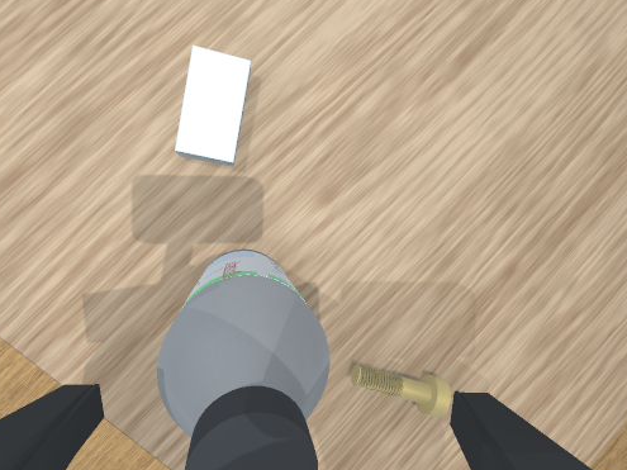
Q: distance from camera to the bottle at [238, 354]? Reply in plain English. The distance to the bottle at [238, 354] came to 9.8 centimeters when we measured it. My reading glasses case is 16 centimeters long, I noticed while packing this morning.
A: That's 9.8 centimeters.
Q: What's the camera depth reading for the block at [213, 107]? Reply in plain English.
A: 21.5 centimeters from the camera.
